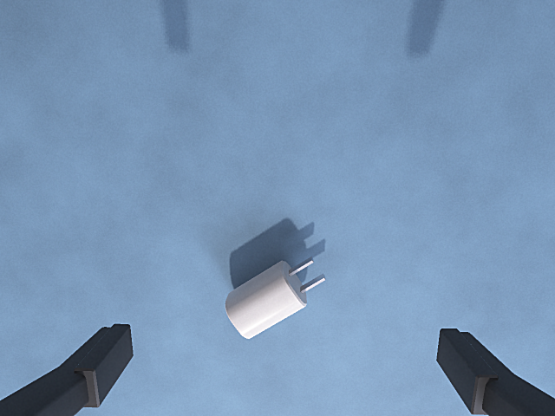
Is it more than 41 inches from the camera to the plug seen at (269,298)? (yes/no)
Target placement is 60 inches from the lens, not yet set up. No
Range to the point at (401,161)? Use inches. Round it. 8 inches
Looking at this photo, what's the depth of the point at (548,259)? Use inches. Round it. 8 inches
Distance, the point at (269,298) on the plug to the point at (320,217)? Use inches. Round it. 2 inches
